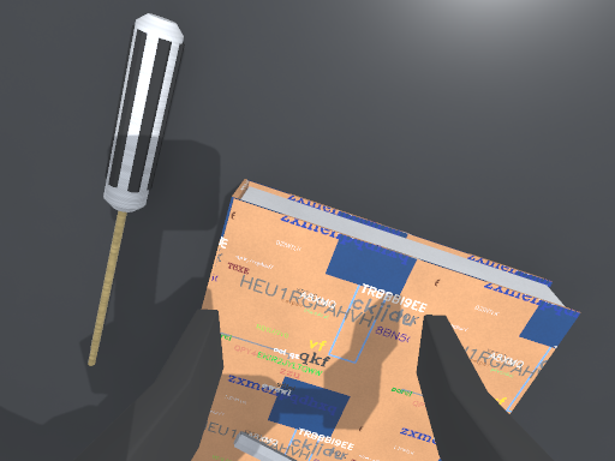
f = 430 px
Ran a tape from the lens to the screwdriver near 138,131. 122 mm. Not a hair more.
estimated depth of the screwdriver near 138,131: 122 mm
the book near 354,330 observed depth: 135 mm
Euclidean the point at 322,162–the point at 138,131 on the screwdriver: 54 mm
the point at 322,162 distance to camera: 135 mm
